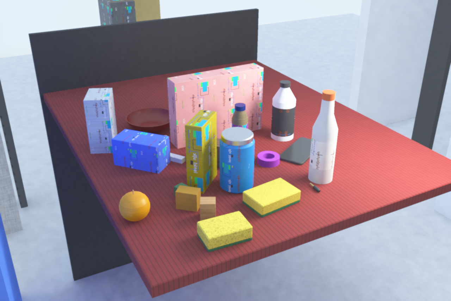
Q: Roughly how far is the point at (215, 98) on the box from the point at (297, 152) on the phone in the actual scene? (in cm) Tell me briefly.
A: Somewhere around 27.5 cm.
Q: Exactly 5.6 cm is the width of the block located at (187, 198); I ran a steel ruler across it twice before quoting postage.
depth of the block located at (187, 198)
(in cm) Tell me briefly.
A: Depth: 110.9 cm.
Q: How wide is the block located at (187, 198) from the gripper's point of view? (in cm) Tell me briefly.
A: 5.6 cm wide.
